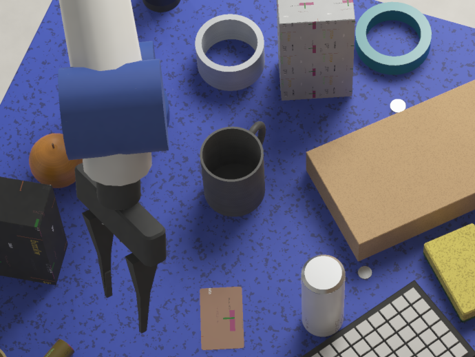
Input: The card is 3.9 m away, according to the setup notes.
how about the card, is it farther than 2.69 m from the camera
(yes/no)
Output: Yes.
